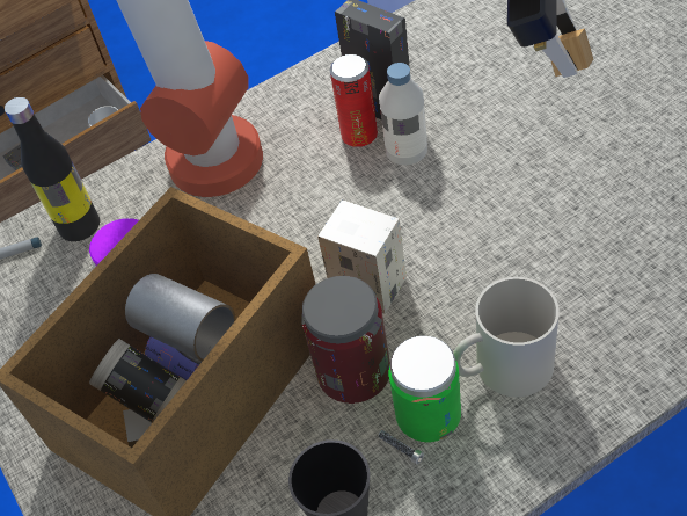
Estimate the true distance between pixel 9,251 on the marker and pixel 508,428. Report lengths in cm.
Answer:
72cm
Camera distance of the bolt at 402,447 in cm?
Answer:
109.9cm
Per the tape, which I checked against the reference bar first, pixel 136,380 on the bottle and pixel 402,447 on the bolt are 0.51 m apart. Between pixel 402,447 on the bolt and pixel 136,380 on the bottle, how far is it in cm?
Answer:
51cm
